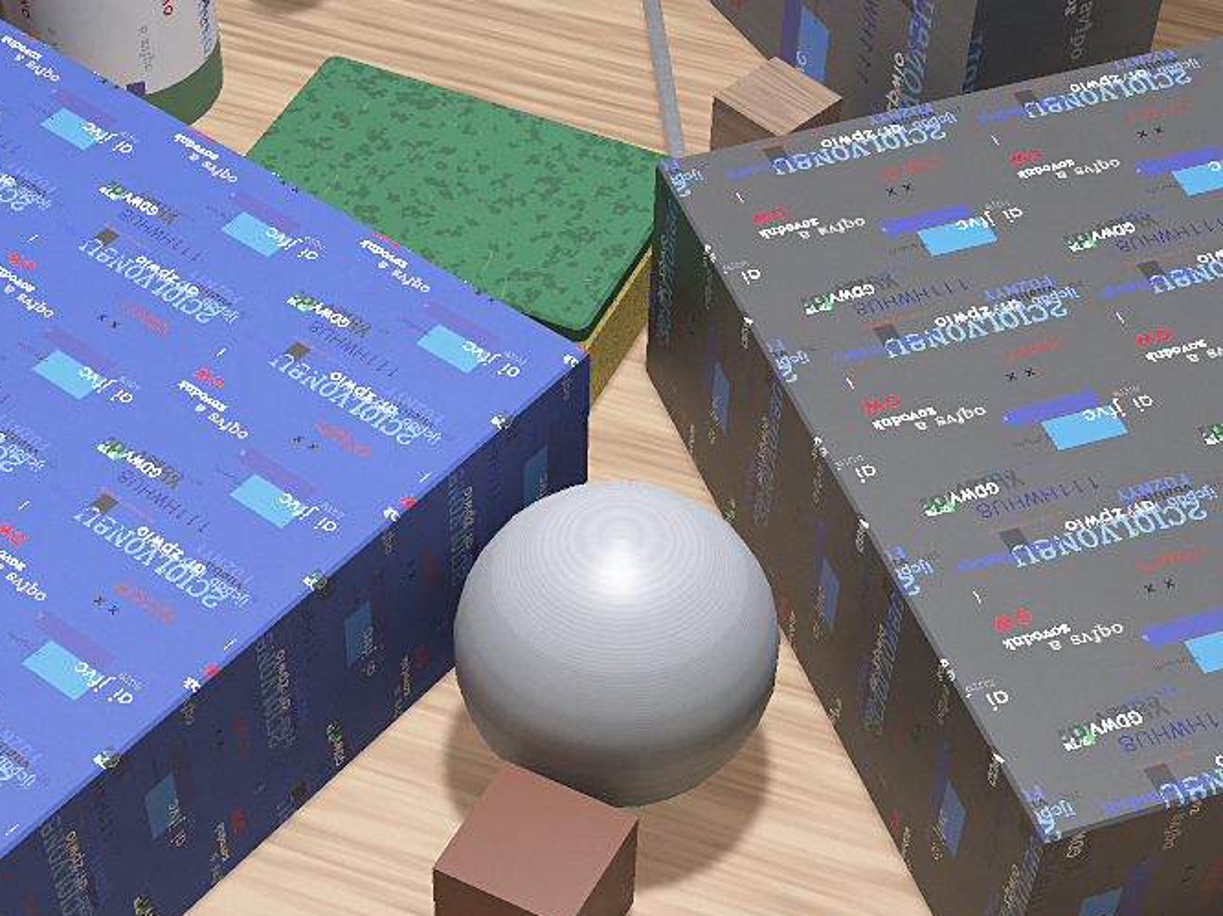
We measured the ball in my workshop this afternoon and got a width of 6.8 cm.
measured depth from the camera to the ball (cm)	50.3
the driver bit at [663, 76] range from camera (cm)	70.5
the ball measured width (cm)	6.8
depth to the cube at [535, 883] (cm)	50.5
